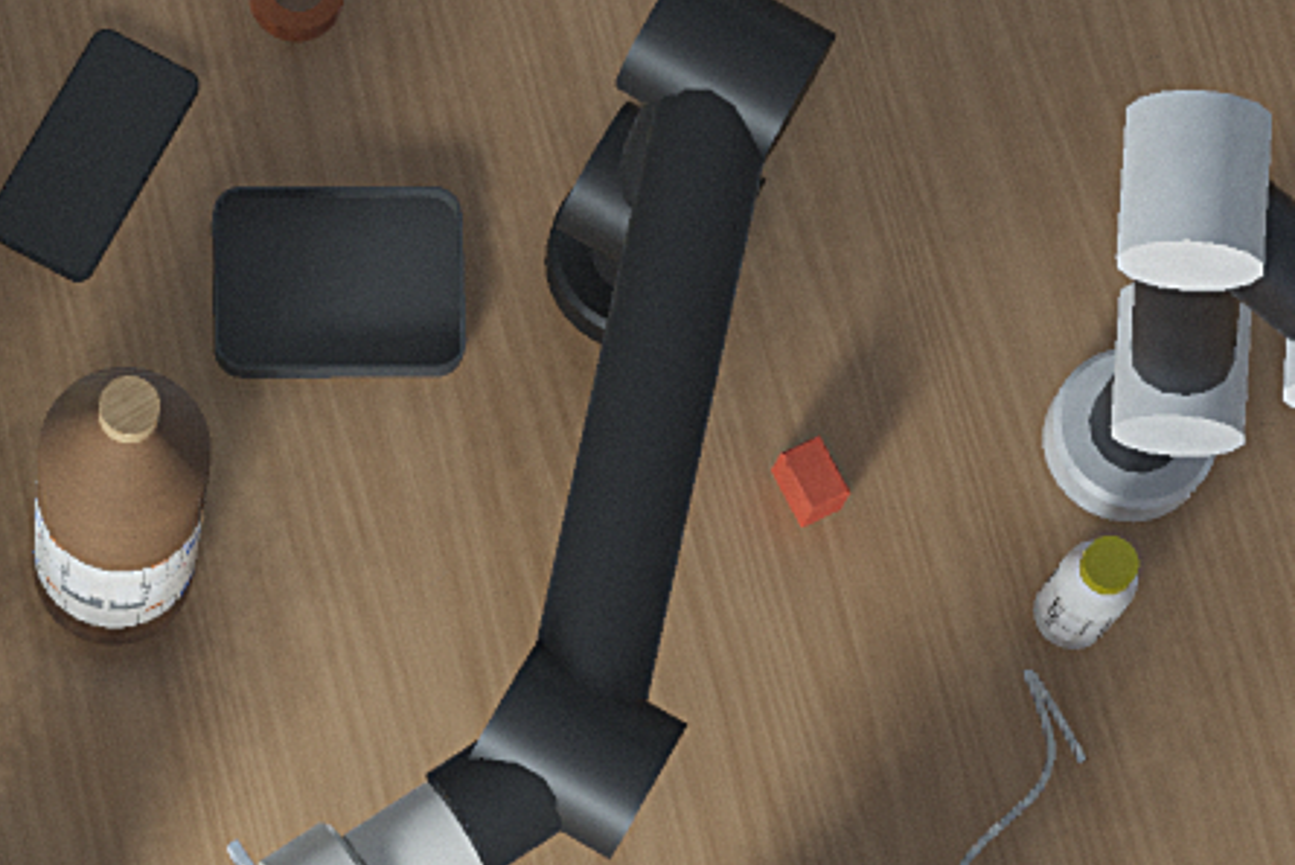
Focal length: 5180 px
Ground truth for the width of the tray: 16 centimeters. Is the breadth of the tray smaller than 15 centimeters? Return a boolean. False
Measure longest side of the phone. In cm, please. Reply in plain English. The true length of the phone, not its pixel size, is 16 centimeters.
